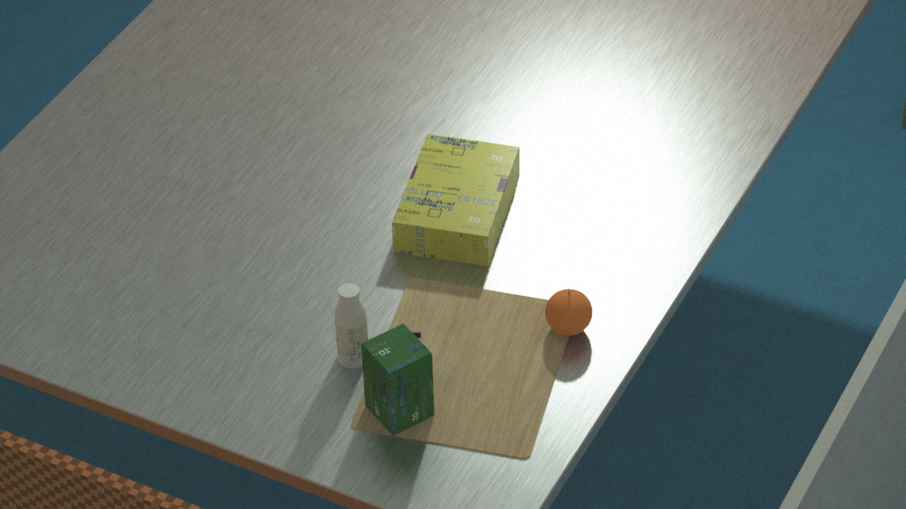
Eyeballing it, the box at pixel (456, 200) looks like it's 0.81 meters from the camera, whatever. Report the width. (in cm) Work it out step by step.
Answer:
Distance from the camera ≈ 365.0 cm
Edge pixels: (404, 191), (508, 207)
Apparent size = √((508 − 404)² + (207 − 191)²) = 105 px
Focal length ≈ 2390 px
Physical size = distance from the camera × apparent size / focal length = 365.0 × 105 / 2390 = 16.0 cm
